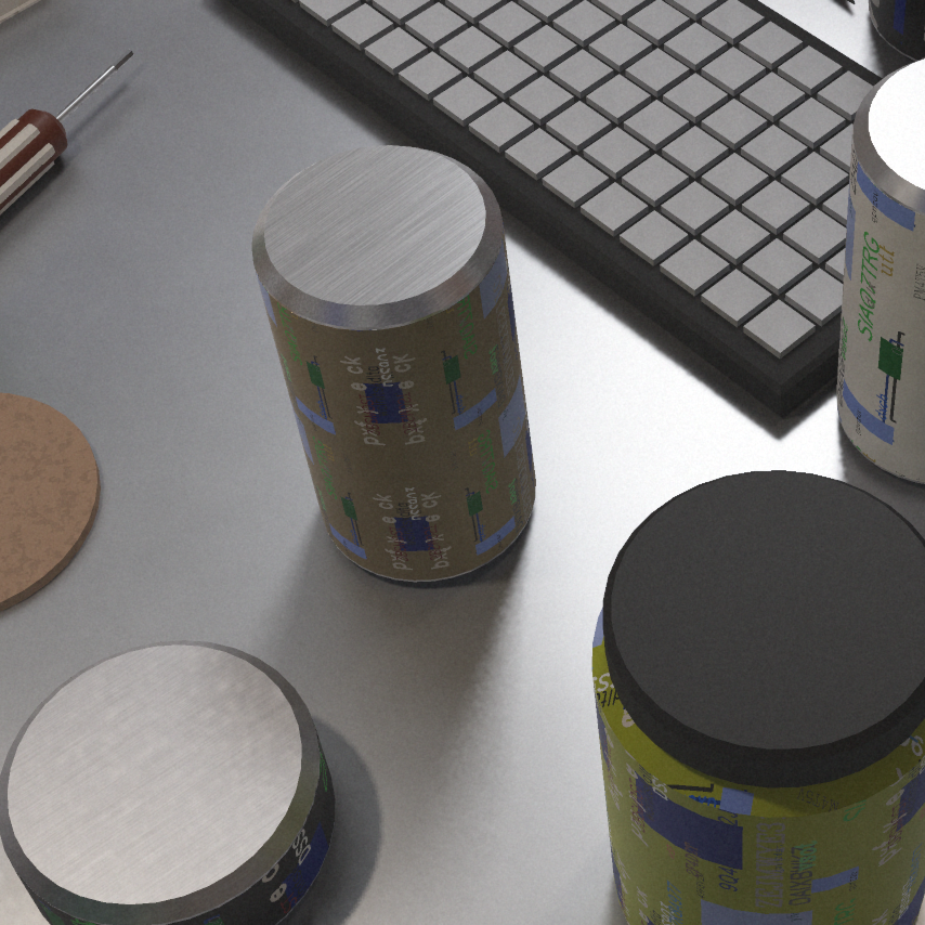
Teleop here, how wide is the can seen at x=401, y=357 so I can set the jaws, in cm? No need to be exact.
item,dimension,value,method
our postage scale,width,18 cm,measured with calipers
6 cm
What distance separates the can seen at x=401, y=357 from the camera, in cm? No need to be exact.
53 cm
